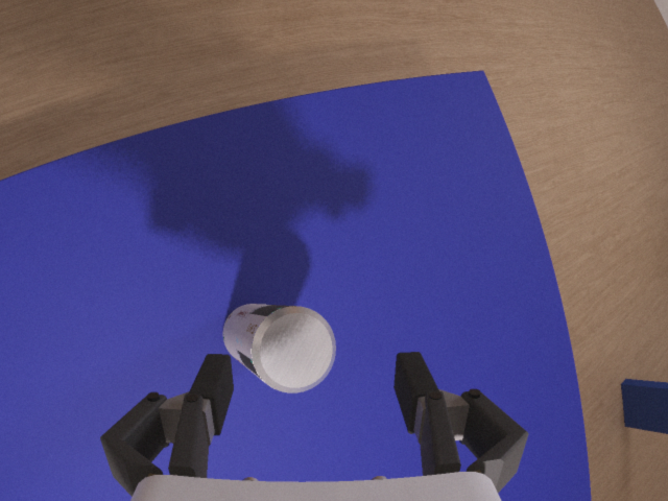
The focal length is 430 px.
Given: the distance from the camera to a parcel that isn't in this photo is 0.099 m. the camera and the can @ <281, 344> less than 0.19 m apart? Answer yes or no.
no

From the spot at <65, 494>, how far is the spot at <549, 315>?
Estimated: 0.592 m.

